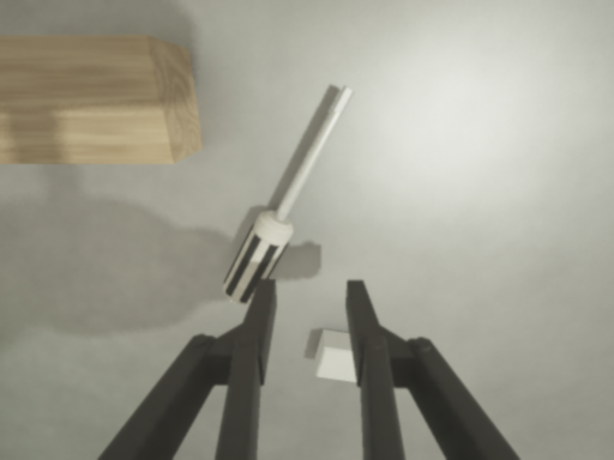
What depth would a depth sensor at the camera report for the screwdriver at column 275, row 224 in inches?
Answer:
5.3
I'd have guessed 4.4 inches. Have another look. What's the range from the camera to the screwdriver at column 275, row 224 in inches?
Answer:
5.3
